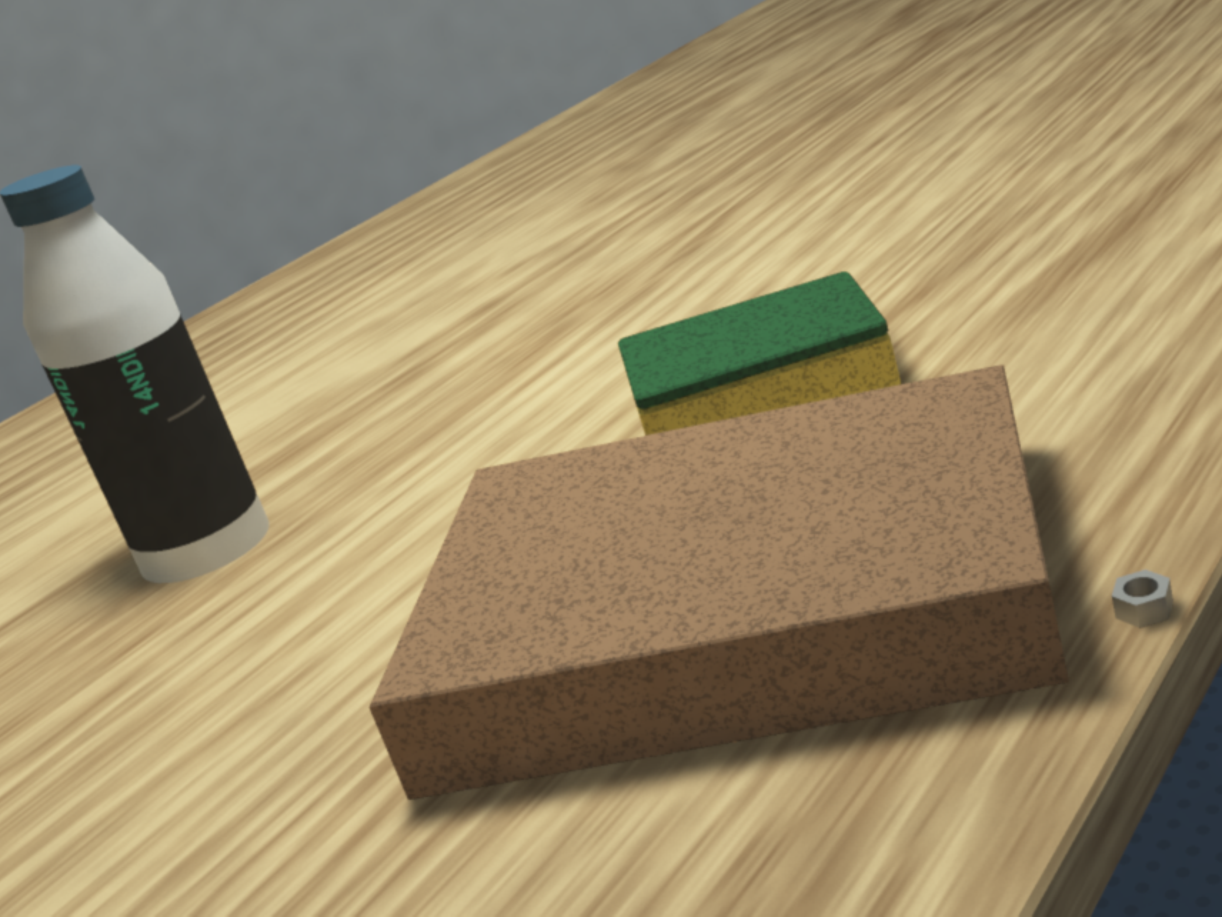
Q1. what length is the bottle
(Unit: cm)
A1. 16.9cm

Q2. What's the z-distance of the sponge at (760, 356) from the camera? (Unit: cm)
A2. 62.8cm

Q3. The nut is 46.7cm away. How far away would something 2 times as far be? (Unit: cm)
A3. 93.4cm

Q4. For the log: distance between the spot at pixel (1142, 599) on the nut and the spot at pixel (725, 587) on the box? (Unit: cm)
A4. 12.4cm

